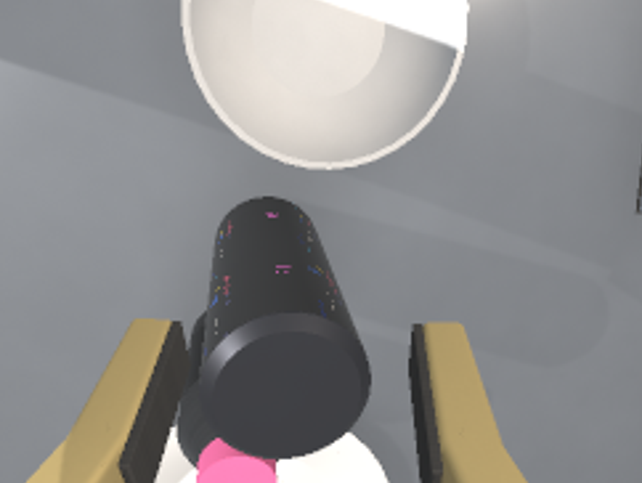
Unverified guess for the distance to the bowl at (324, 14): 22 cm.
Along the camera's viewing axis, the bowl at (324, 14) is 25.4 cm out.
